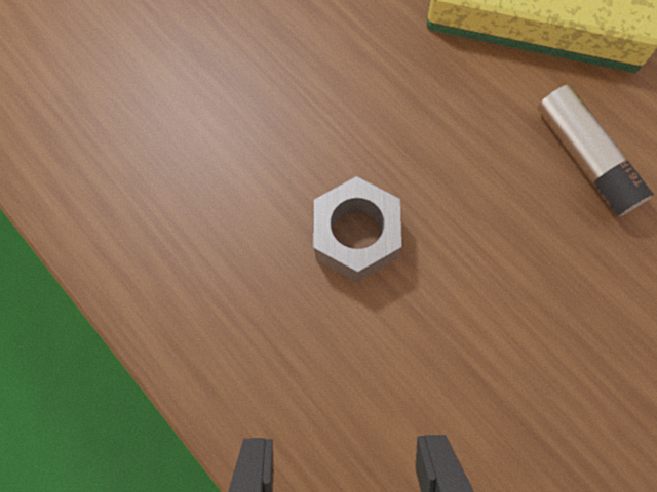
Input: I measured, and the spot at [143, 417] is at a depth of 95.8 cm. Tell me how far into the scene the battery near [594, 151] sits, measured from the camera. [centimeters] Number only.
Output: 25.6
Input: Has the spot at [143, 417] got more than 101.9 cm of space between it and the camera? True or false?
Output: False
